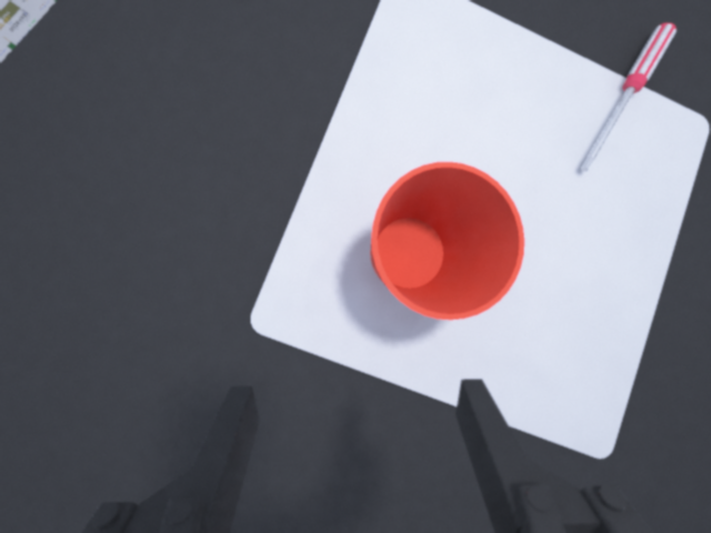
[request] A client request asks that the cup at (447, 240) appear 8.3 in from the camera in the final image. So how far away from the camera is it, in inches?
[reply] about 9.6 in
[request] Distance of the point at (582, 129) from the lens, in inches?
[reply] about 10.9 in
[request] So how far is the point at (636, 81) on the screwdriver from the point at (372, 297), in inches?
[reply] about 10.6 in
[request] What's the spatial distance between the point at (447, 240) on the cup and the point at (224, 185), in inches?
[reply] about 6.4 in
